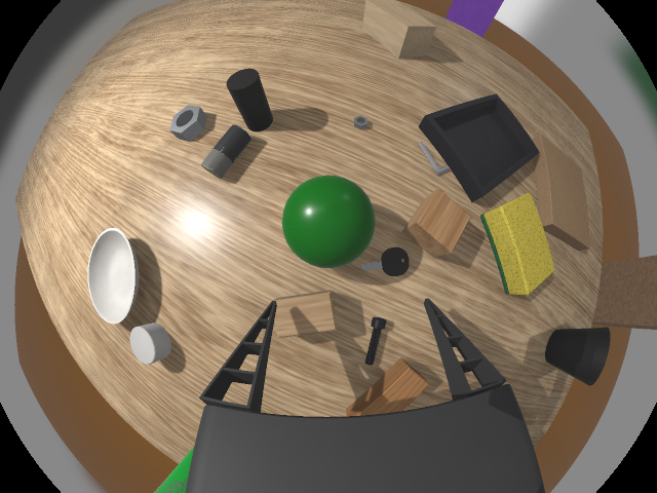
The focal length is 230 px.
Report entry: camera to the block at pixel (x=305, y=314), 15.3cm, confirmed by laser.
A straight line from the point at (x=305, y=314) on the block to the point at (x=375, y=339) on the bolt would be 6.2cm long.
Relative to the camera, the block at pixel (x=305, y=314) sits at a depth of 15.3cm.
